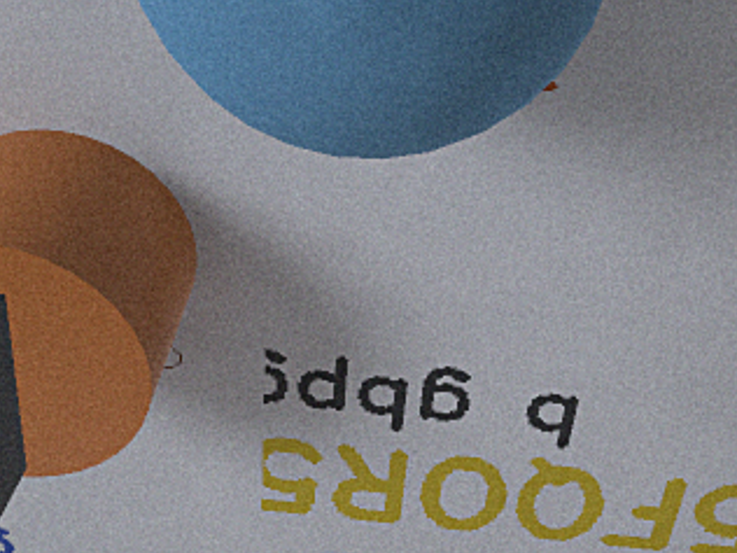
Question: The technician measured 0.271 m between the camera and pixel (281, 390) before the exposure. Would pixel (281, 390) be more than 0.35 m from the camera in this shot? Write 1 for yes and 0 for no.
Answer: 0

